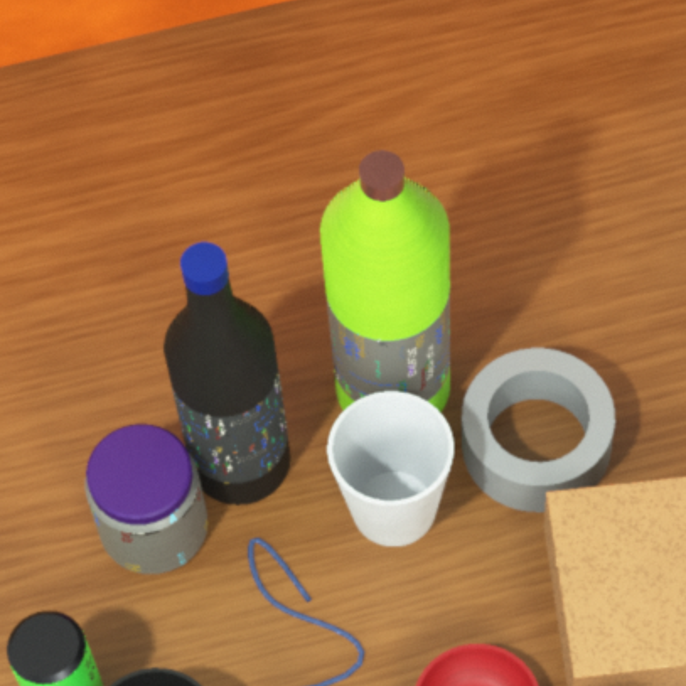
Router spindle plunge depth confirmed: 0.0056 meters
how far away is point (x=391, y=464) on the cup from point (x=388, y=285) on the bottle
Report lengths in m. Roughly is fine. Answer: 0.2 meters
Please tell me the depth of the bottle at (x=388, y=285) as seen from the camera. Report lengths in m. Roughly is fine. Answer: 1.7 meters
